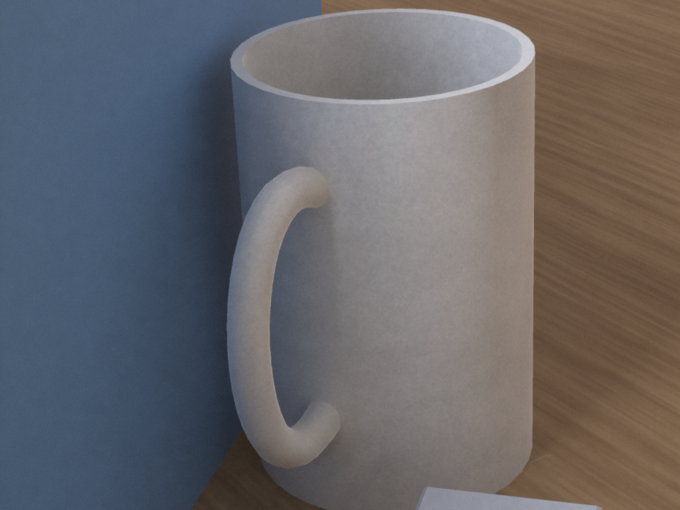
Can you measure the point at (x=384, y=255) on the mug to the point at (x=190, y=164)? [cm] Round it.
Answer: 6
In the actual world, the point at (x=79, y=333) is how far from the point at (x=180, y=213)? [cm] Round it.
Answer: 6
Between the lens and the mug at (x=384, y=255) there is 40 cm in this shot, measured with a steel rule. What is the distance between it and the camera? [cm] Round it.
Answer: 40
